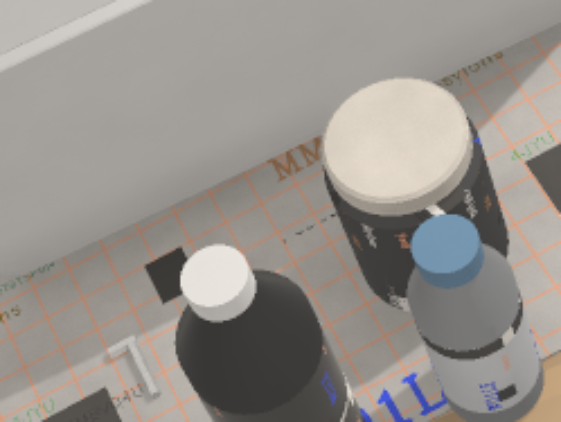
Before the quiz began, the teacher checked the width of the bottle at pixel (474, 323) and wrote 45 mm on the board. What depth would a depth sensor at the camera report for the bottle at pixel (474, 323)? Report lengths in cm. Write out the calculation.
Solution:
Actual span = 4.5 cm (your figure)
Endpoints: (422, 339), (520, 301)
Apparent span = √((520 - 422)² + (339 - 301)²) = 105 px
Focal length ≈ 2110 px
Distance = focal length · actual span / apparent span = 2110 · 4.5 / 105 = 90.4 cm
